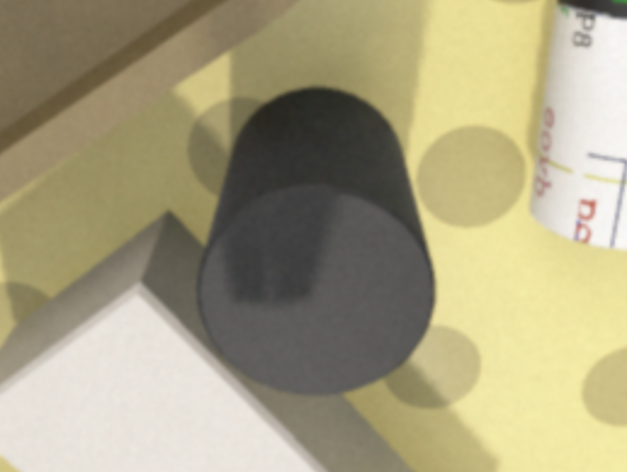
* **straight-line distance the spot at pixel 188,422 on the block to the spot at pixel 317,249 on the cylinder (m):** 0.061
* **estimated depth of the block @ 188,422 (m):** 0.177
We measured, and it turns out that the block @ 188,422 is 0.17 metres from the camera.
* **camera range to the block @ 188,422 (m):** 0.17
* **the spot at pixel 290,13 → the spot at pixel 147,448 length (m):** 0.093
